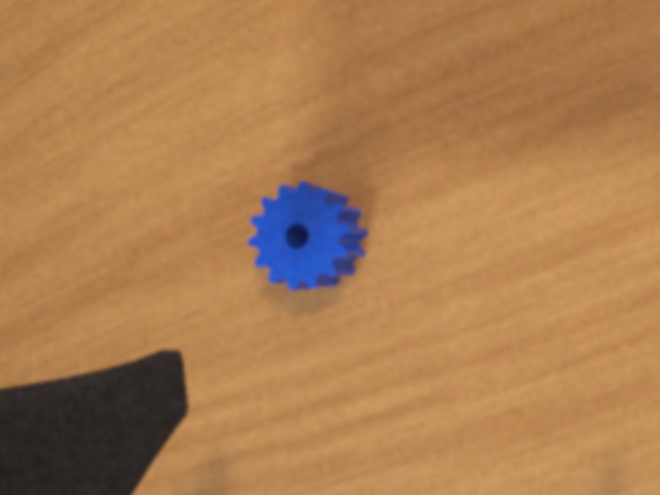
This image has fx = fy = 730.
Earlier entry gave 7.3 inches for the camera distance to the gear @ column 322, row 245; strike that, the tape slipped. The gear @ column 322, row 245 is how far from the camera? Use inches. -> 7.9 inches.
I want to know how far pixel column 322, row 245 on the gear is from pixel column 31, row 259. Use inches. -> 4.9 inches.
